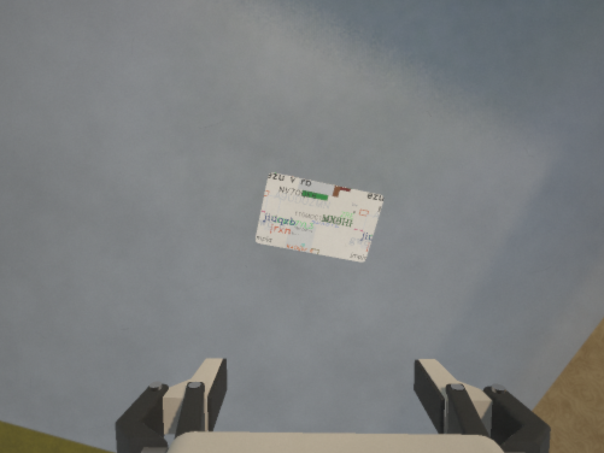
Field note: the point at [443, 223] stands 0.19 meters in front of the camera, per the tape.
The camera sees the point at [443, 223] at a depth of 0.19 meters.
